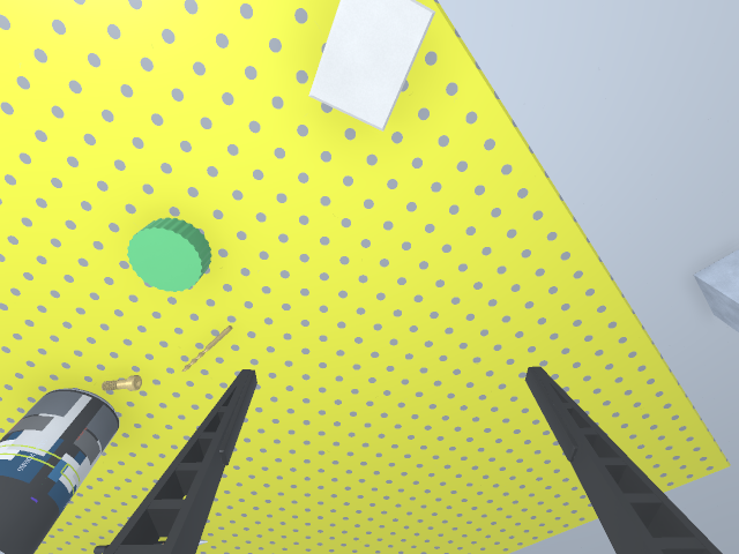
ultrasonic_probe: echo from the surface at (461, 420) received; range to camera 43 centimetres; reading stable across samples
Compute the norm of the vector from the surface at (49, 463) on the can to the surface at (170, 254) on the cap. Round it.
23 centimetres.
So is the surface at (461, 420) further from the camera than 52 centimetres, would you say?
No.
